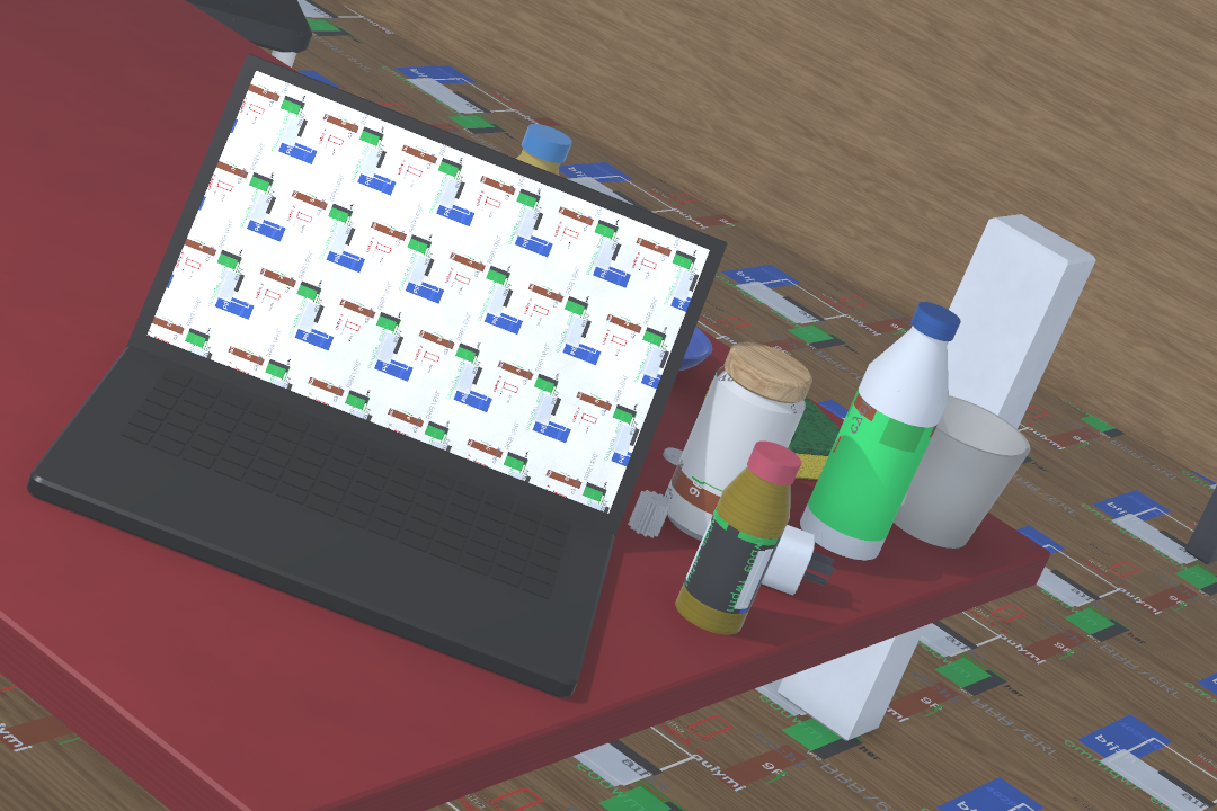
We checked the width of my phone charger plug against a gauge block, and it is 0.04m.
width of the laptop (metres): 0.32
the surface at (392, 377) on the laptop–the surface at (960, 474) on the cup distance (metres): 0.42
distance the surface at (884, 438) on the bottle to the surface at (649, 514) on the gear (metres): 0.17
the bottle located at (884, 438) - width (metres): 0.06
